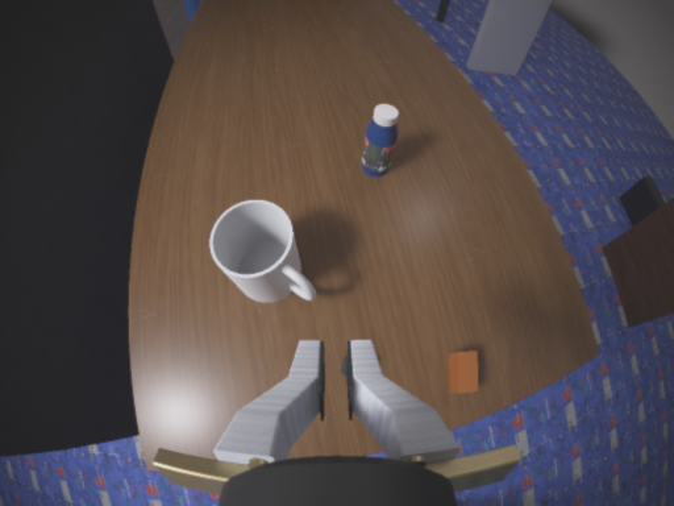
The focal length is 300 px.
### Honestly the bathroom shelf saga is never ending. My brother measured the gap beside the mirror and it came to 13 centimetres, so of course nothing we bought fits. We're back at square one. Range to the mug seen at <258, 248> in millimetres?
382 mm

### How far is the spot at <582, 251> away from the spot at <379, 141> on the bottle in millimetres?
1326 mm

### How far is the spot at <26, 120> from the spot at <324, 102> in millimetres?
645 mm

